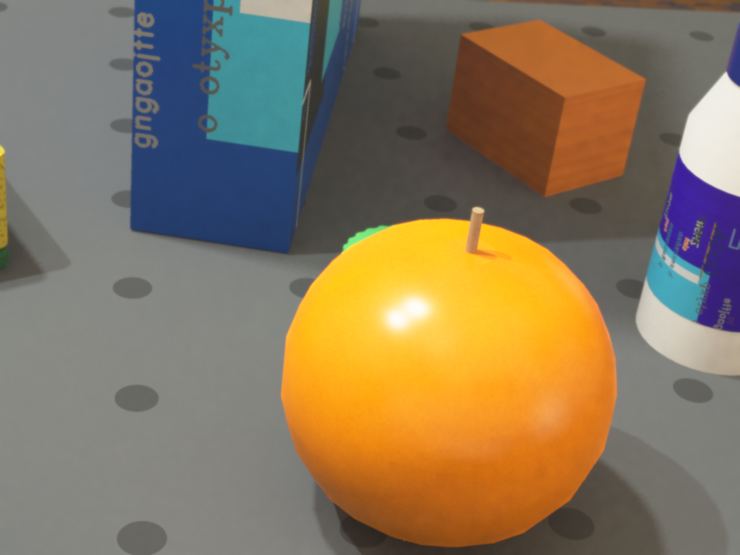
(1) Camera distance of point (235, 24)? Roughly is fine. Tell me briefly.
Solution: Point (235, 24) is at a depth of 0.38m.
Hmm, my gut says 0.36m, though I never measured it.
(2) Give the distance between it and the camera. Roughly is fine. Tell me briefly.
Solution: The camera sees point (235, 24) at a depth of 0.38m.
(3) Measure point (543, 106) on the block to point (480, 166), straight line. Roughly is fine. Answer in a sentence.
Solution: A straight line from point (543, 106) on the block to point (480, 166) would be 0.04m long.
